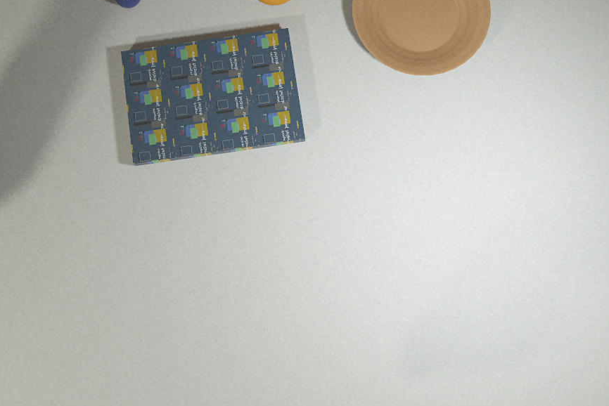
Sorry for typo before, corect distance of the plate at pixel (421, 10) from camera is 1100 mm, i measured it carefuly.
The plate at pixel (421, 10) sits 1100 mm from the camera.
